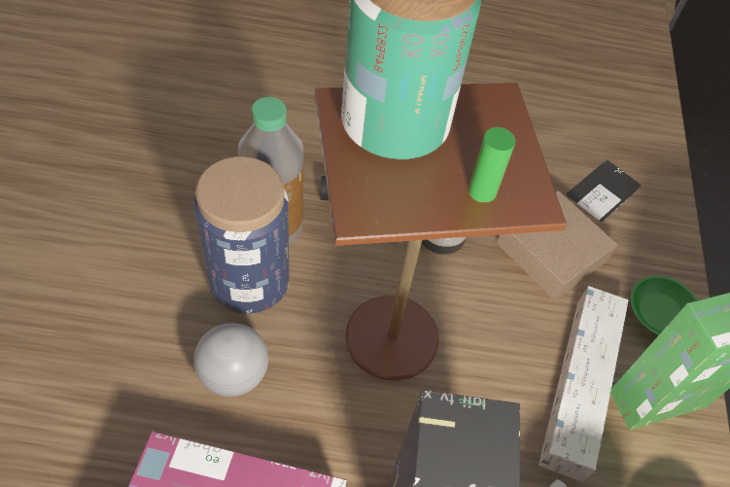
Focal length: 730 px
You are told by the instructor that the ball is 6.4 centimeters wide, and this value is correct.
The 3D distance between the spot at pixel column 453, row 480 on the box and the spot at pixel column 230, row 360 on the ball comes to 25.3 centimeters.
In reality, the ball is 6.4 centimeters wide.
